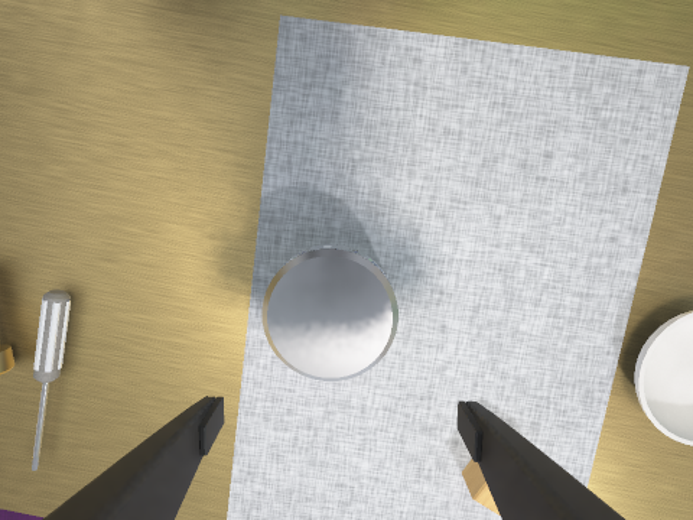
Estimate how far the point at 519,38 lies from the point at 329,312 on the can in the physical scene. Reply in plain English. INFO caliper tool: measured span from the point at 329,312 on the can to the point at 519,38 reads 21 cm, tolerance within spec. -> No need to estimate: it's 21 cm.
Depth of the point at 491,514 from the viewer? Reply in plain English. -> Depth: 31.1 cm.
